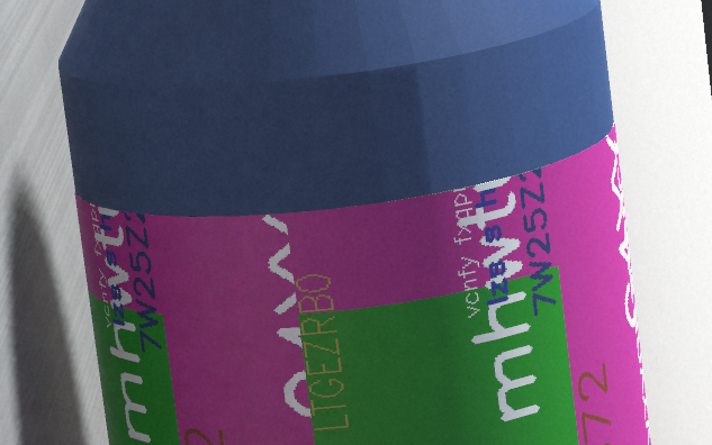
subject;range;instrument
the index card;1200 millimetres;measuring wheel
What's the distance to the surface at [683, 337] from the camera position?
About 630 millimetres.
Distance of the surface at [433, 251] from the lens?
About 494 millimetres.
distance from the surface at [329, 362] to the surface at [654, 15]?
About 139 millimetres.
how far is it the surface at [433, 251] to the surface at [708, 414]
About 148 millimetres.
